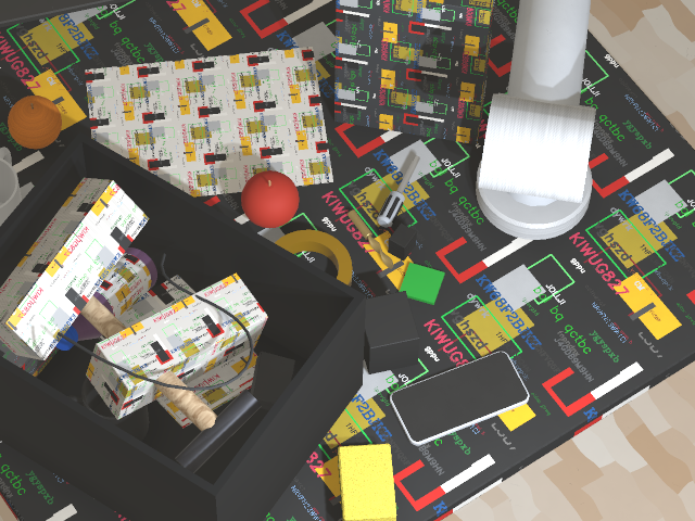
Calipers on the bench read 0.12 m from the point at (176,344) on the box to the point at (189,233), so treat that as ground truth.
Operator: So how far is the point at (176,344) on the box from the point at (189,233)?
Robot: The stated value is 0.12 m.
